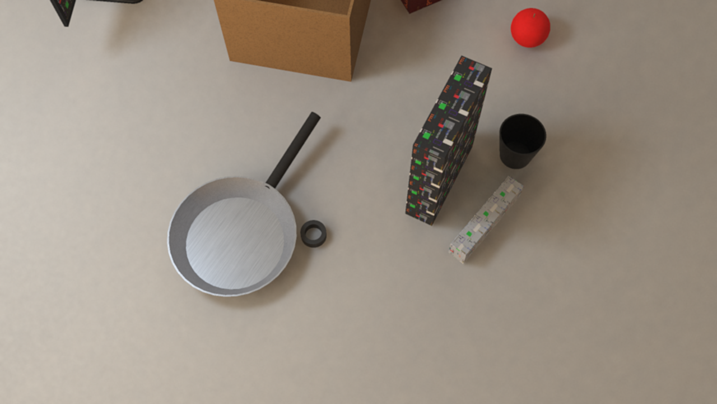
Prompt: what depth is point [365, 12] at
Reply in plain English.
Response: 1.78 m.

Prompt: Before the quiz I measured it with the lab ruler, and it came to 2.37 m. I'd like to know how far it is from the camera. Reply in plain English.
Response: From what you told me, 2.37 m.

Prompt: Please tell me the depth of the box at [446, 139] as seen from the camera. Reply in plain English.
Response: The camera is 1.83 m from the box at [446, 139].

